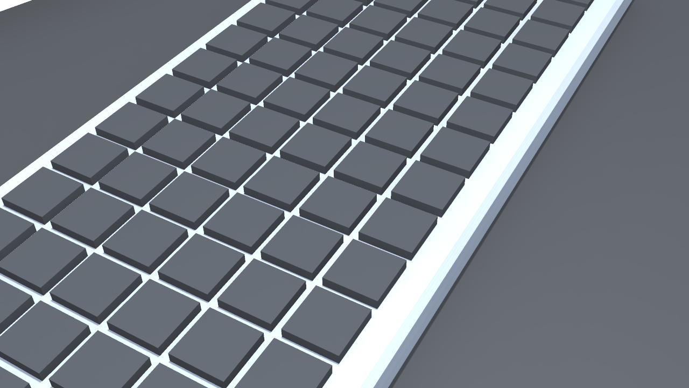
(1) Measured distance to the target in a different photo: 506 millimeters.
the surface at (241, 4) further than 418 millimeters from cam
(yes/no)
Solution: no
